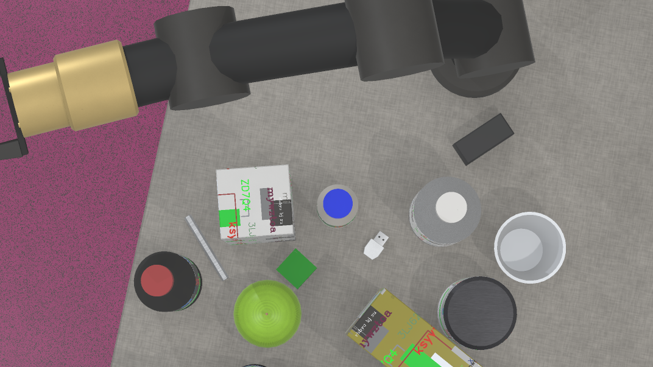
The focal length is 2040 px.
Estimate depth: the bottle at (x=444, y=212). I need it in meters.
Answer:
Roughly 1.97 metres
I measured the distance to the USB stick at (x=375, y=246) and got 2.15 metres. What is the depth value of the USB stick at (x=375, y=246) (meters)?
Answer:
2.15 metres
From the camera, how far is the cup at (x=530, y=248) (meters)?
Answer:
Roughly 2.15 metres
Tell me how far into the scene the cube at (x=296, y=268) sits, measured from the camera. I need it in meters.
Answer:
Roughly 2.13 metres
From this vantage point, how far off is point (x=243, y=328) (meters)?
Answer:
Roughly 2.1 metres
